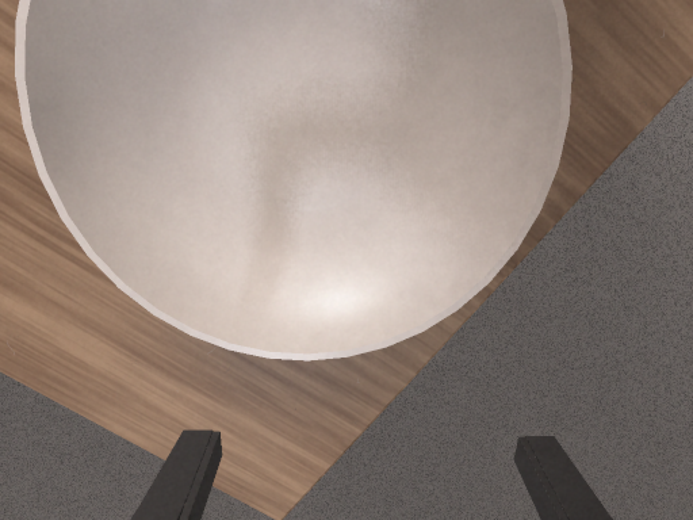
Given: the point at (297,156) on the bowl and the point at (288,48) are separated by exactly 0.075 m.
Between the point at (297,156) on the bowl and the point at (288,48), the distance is 0.075 m.
